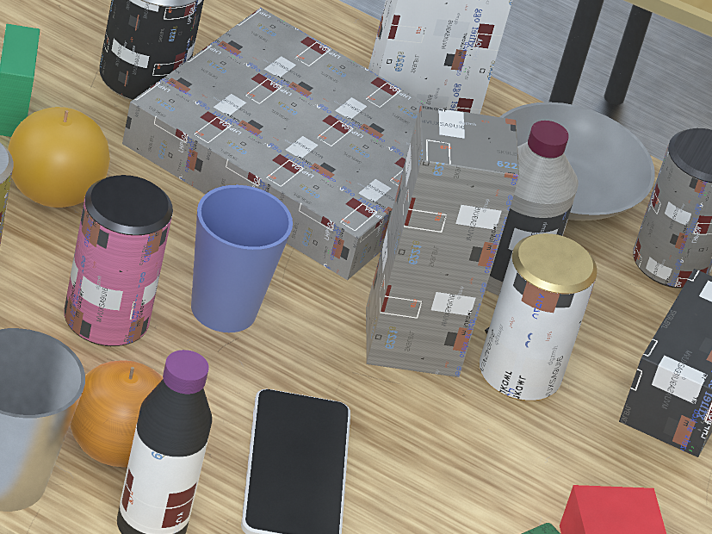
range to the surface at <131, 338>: 2.4 m
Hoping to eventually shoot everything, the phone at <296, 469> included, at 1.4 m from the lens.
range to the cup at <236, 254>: 2.4 m
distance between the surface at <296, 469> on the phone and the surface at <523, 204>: 0.3 m
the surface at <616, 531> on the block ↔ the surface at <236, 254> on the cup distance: 0.4 m
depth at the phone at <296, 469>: 2.4 m
